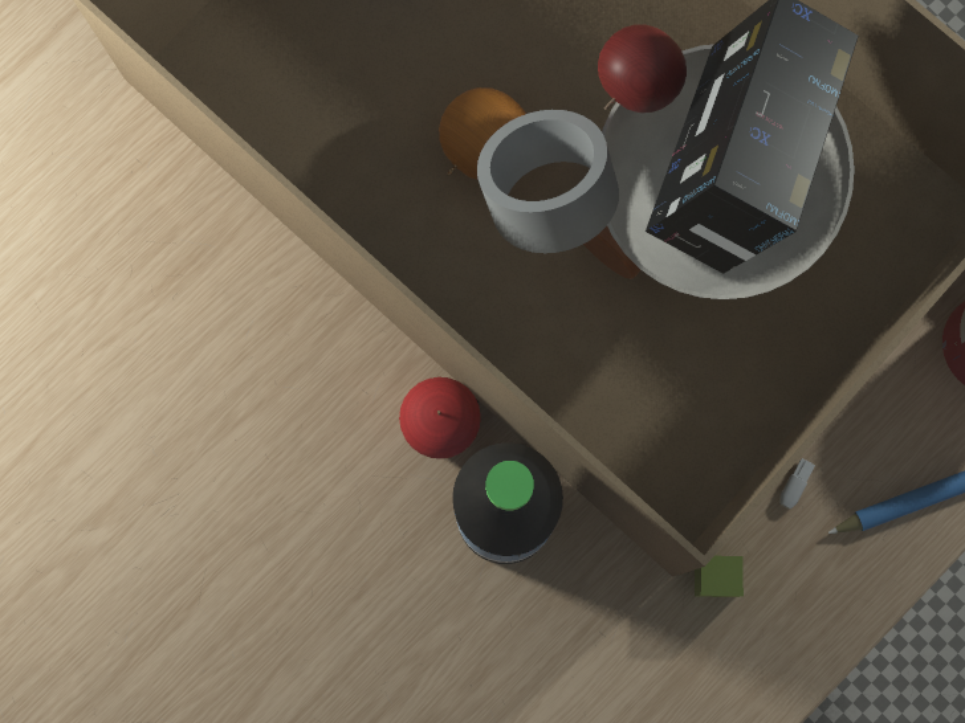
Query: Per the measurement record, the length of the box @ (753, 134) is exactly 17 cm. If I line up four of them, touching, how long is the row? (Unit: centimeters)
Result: Going by the figure you gave, it's 68 cm.
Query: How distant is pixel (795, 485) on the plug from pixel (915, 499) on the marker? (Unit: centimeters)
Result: Straight line: 8 cm.
